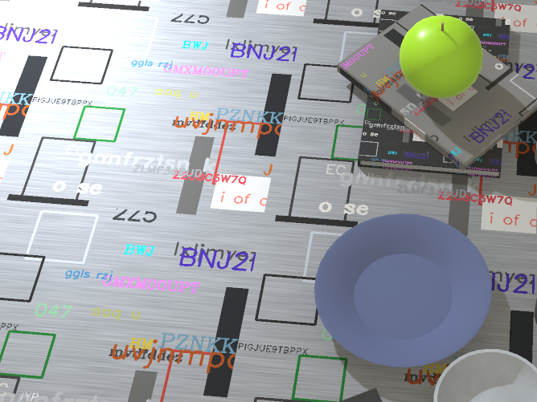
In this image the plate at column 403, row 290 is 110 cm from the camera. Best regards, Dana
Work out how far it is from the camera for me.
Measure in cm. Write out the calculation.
Depth = 110.0 cm (your figure)
Answer: 110.0 cm
